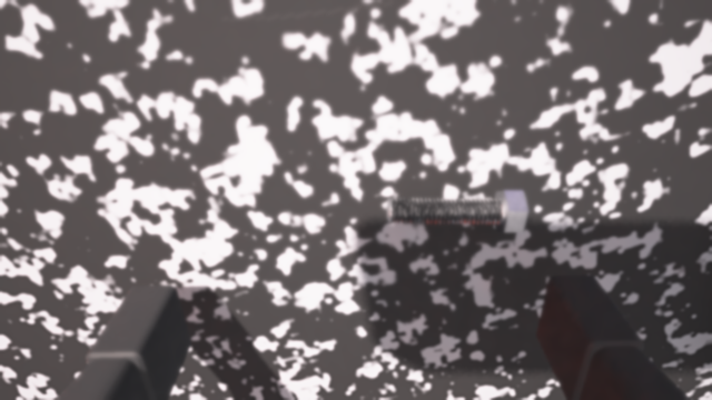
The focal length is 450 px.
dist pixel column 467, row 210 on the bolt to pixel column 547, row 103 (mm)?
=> 24
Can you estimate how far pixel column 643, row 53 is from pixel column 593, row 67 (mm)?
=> 8
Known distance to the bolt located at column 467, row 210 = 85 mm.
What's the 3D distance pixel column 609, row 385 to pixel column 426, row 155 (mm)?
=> 47
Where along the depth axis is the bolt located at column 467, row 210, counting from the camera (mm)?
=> 85
